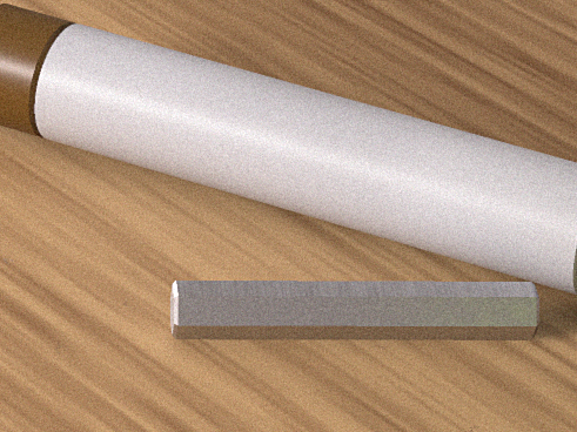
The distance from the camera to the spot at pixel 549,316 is 44.6 centimeters.
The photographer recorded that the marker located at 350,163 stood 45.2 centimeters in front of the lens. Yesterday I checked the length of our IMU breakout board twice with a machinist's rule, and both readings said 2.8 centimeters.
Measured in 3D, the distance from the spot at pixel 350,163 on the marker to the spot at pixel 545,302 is 3.1 centimeters.
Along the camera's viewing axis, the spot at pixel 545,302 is 44.9 centimeters out.
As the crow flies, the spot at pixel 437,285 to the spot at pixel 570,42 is 8.8 centimeters.
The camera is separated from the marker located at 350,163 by 45.2 centimeters.
